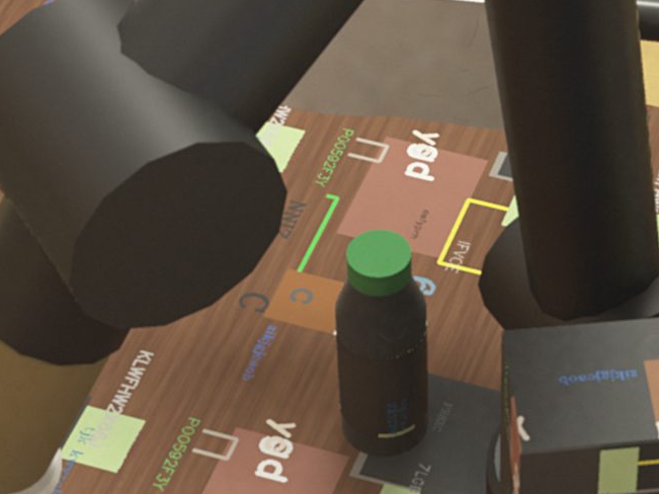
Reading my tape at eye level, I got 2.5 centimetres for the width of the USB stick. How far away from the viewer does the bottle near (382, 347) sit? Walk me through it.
True size ≈ 4.2 cm
Endpoints: (337, 344), (427, 342)
Apparent size = √((427 - 337)² + (344 - 342)²) = 90 px
Focal length ≈ 2560 px
Depth = focal length · true size / apparent size = 2560 · 4.2 / 90 = 119.5 cm
